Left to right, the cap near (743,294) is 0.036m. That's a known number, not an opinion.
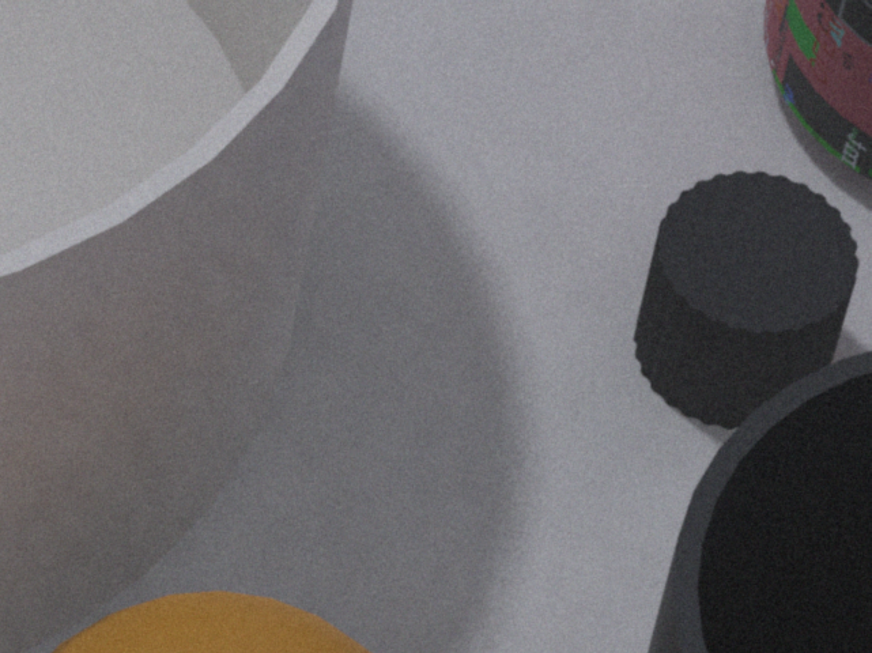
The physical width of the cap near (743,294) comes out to 0.036m.
